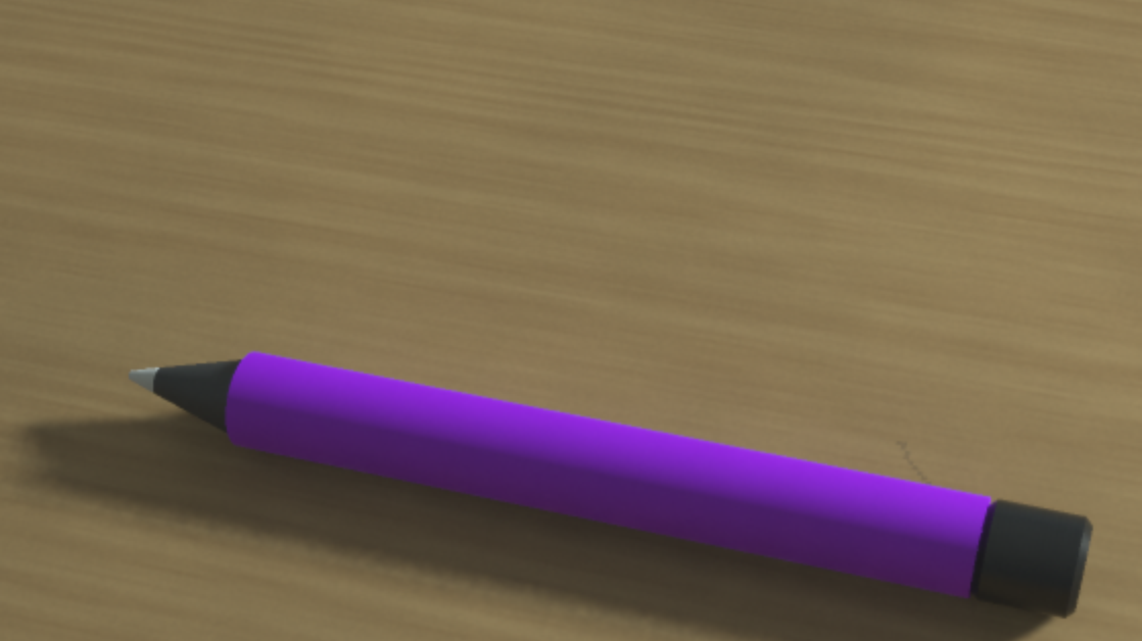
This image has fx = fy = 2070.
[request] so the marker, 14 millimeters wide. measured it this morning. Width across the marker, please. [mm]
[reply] 14
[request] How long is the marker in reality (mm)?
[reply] 147
